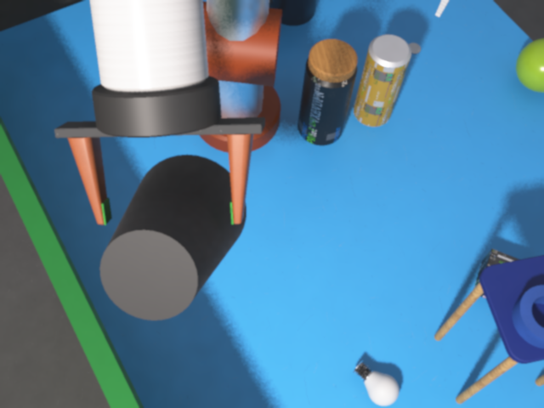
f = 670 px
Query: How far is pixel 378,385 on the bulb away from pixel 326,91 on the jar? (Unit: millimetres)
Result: 345
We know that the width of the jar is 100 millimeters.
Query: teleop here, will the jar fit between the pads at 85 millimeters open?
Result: no
